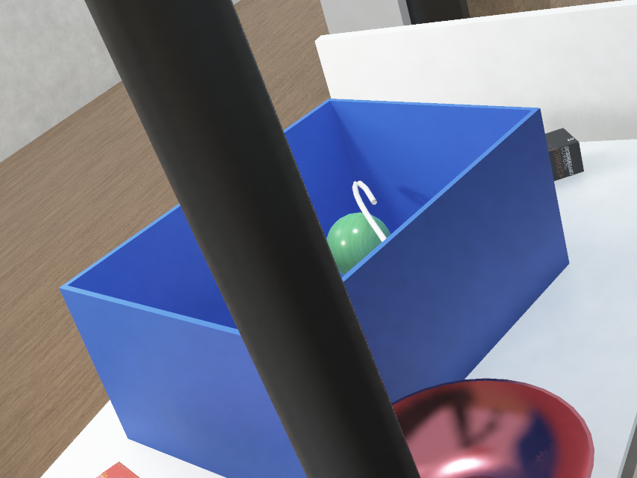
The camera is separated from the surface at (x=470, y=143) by 40.7 in.
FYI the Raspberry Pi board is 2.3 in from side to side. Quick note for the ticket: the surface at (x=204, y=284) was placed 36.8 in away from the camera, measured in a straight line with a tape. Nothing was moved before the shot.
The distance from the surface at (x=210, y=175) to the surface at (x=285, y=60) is 156.7 in.
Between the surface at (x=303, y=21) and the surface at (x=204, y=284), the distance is 155.6 in.
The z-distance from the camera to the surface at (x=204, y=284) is 36.8 in.
